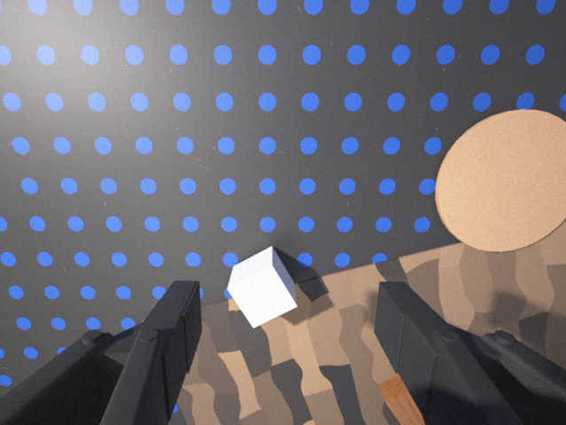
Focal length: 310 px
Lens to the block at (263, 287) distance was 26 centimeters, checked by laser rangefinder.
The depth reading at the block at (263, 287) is 26 centimeters.
